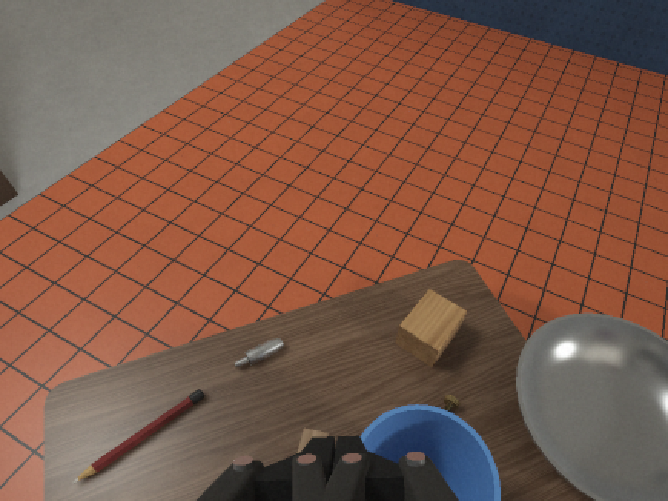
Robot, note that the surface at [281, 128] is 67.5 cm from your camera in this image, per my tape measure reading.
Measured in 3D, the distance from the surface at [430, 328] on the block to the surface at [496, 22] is 75.9 cm.
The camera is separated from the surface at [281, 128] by 67.5 cm.
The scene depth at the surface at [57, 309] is 46.8 cm.
